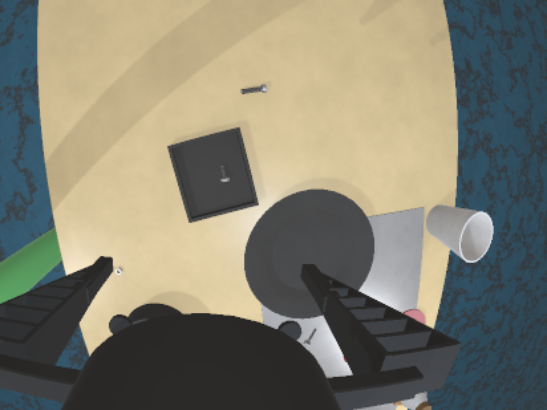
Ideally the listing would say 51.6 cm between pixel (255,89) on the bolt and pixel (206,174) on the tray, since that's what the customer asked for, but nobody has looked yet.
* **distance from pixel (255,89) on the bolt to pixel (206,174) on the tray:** 13.6 cm
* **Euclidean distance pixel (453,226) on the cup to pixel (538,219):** 194.6 cm
